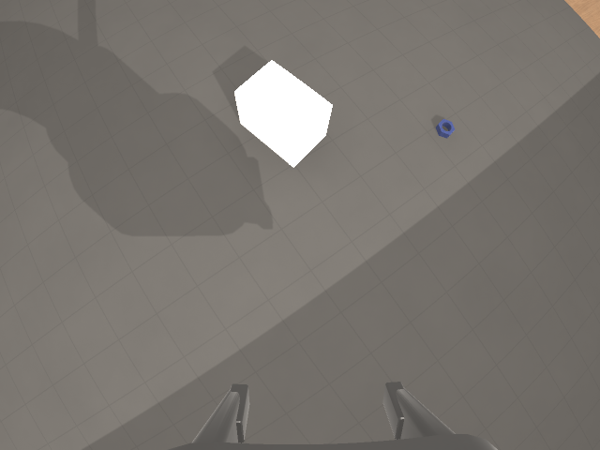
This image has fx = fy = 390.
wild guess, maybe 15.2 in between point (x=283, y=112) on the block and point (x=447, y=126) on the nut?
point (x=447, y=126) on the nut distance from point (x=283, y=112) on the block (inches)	5.5
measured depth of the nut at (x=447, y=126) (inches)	11.5
